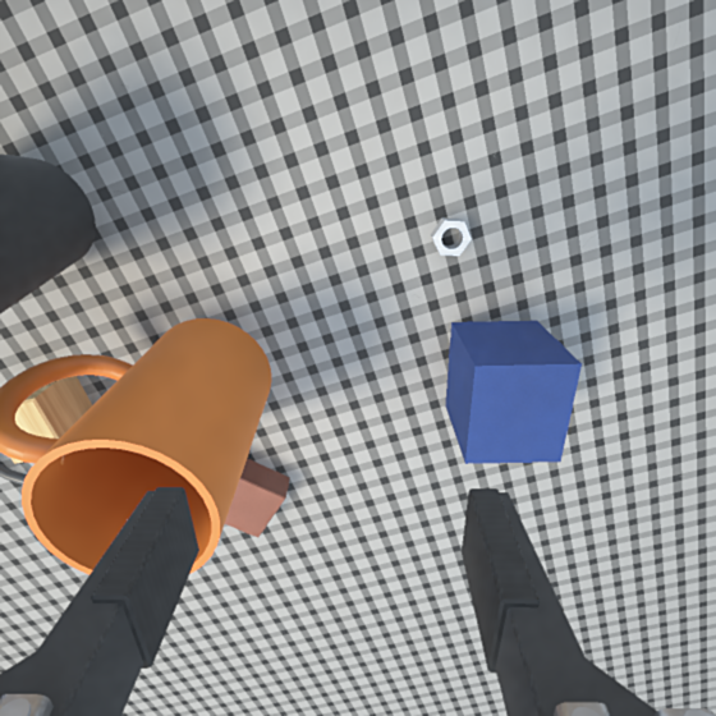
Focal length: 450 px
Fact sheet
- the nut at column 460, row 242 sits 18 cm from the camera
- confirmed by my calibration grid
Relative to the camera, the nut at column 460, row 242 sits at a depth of 18 cm.
